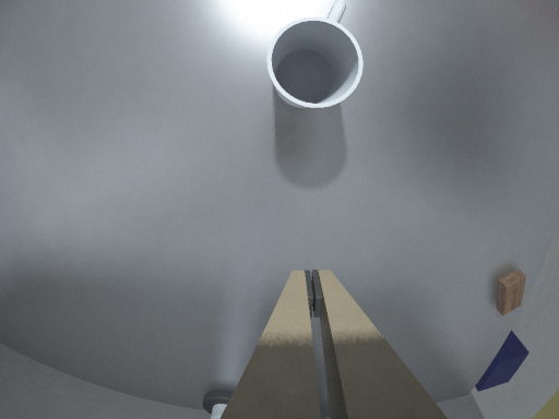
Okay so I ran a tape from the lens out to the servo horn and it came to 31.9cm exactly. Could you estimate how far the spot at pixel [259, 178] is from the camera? 31.4cm
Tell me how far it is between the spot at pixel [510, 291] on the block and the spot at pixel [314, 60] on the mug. 45.2cm
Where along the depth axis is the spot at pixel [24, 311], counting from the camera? 41.6cm
